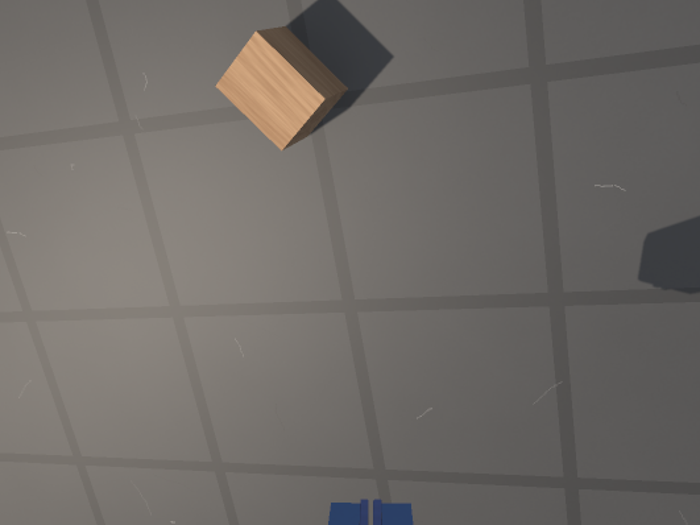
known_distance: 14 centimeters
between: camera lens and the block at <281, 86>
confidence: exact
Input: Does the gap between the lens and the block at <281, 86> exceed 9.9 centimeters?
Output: yes
